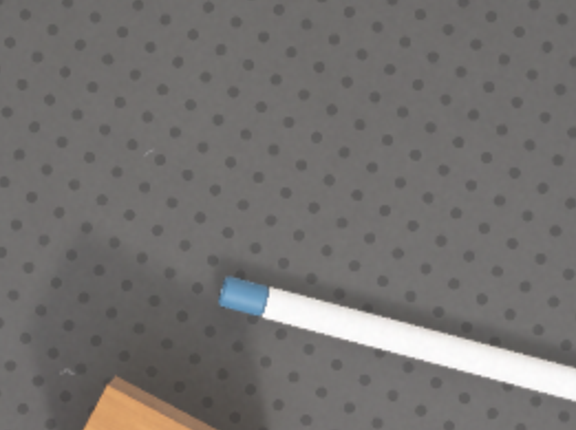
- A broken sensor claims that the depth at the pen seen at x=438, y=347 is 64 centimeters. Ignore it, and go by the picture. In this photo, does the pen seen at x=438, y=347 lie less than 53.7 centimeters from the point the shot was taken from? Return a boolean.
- True
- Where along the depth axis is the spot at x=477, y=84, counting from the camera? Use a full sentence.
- In camera coordinates, the spot at x=477, y=84 has a depth of 31.6 centimeters.
